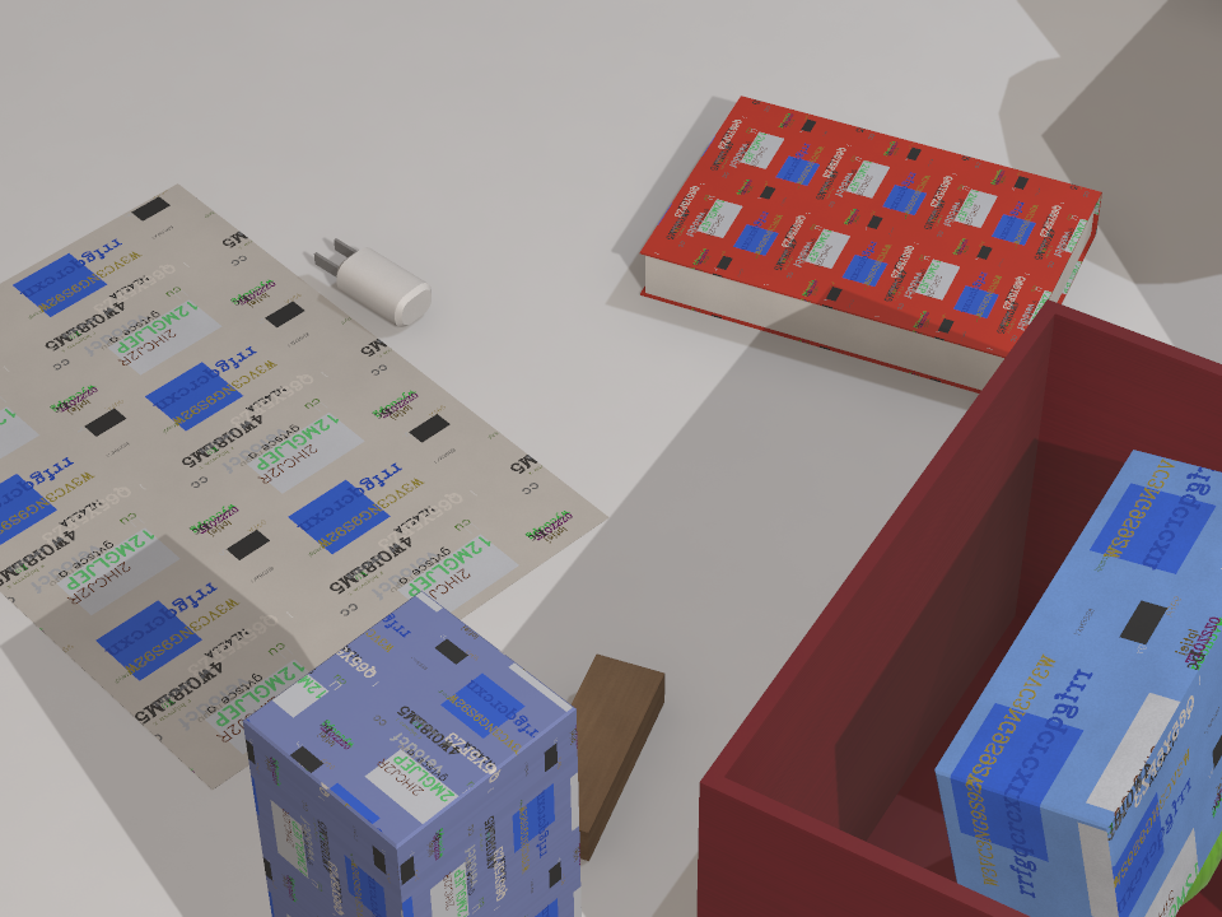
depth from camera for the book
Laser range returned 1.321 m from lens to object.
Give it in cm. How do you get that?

Distance from the camera ≈ 132.1 cm, as given
Answer: 132.1 cm
